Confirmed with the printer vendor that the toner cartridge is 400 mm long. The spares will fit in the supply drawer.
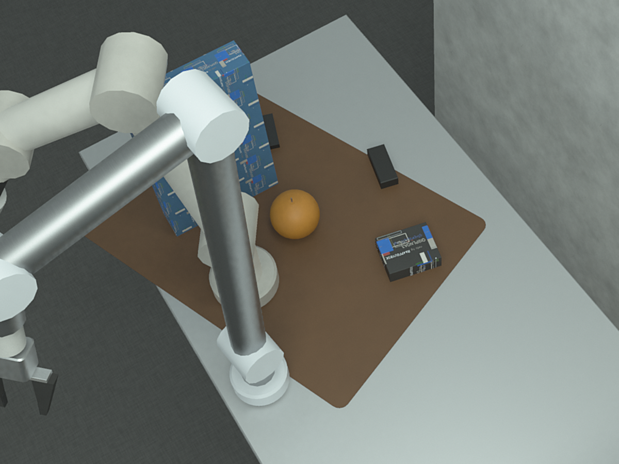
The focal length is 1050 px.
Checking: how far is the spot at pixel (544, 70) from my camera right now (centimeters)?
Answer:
about 185.7 cm
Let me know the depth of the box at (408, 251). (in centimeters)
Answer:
about 168.3 cm
